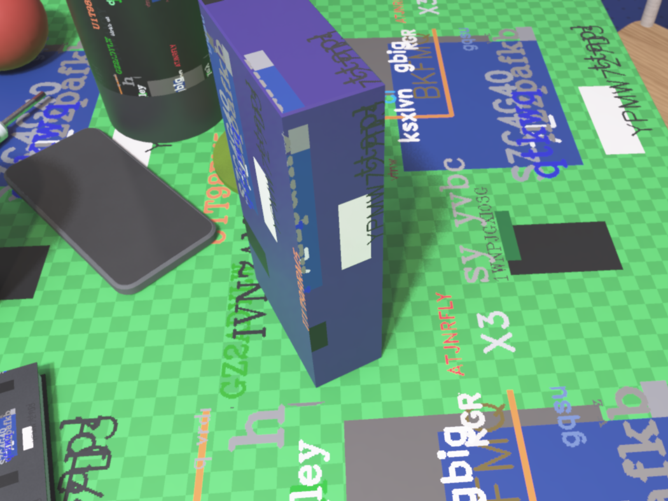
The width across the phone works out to 73 millimeters.
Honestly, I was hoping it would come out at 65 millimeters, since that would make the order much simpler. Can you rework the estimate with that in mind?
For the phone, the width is 73 millimeters.
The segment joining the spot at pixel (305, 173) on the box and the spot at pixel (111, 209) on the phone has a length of 232 millimeters.
